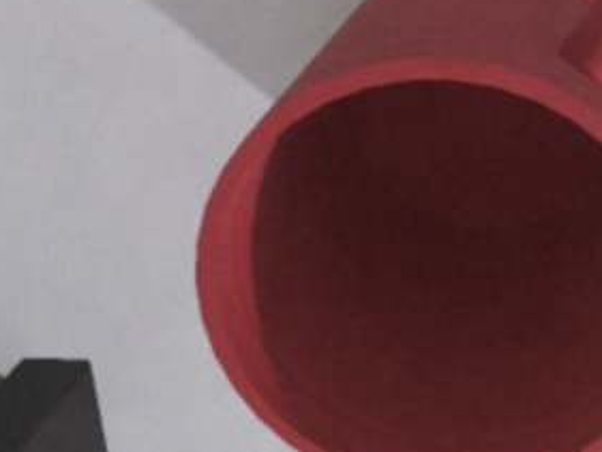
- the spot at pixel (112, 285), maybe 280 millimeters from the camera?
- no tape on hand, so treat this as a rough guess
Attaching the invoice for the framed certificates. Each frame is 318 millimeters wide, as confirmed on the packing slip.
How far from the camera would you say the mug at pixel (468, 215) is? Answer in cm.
That's 26.2cm.
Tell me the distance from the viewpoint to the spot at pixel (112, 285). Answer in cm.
Depth: 30.1cm.
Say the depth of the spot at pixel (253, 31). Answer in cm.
26cm, roughly.
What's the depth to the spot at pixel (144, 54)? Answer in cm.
That's 26.9cm.
